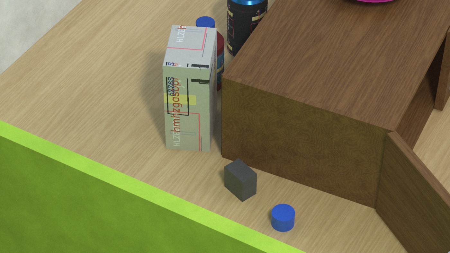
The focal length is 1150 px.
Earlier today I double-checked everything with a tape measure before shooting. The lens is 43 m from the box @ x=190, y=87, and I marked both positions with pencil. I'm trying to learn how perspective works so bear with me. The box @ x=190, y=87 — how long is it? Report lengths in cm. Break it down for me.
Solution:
43 m can't be right, so I'll go by the picture.
Depth ≈ 174.0 cm
Opposite edges: (189, 26), (189, 150)
Size in the image = 150 - 26 = 124 px
Real size = depth * size in the image / focal length = 174.0 * 124 / 1150 = 18.8 cm
